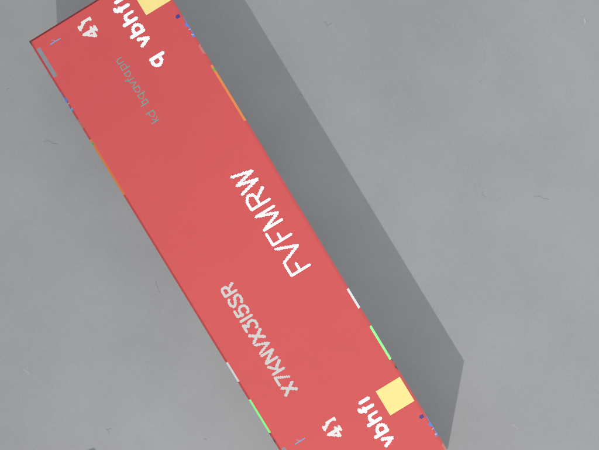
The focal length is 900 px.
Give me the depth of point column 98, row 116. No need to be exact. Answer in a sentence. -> Relative to the camera, point column 98, row 116 sits at a depth of 0.29 m.
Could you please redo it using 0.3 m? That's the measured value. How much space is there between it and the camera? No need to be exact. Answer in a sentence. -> The depth at point column 98, row 116 is 0.3 m.
